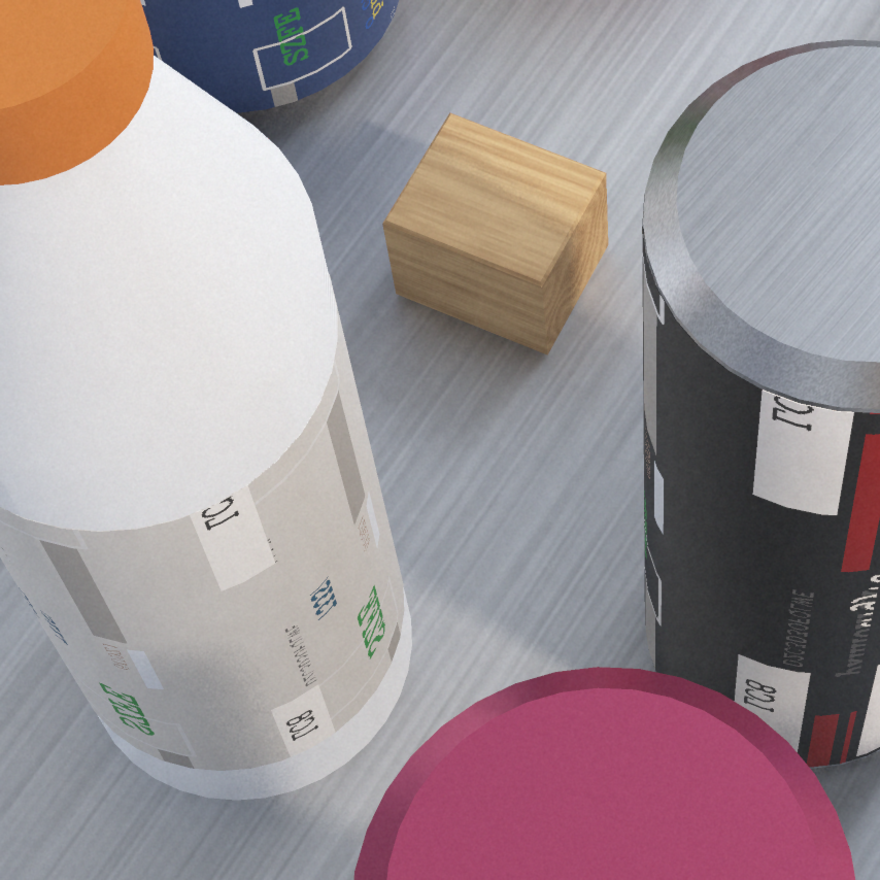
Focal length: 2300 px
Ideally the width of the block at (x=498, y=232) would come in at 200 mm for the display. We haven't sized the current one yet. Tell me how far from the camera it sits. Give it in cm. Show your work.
Real size ~ 3.9 cm
Edges: (401, 193), (593, 270)
Apparent size = sqrt((593 - 401)**2 + (270 - 193)**2) = 207 px
Depth = focal length * real size / apparent size = 2300 * 3.9 / 207 = 43.3 cm
